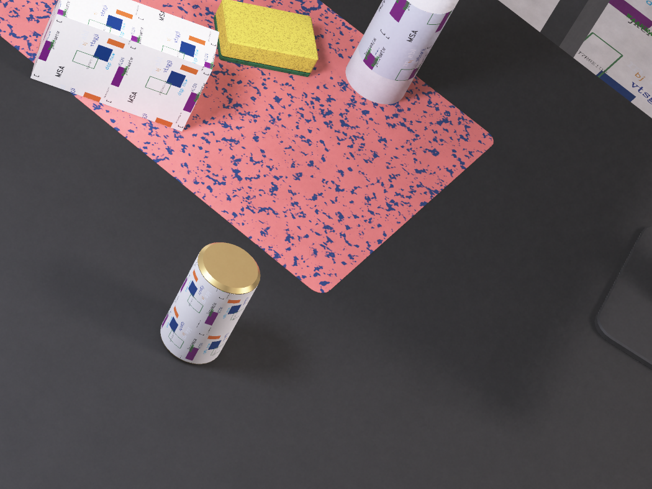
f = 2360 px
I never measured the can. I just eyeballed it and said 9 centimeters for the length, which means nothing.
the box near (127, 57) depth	255 centimeters
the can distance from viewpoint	233 centimeters
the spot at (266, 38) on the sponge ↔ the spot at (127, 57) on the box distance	23 centimeters
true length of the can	13 centimeters
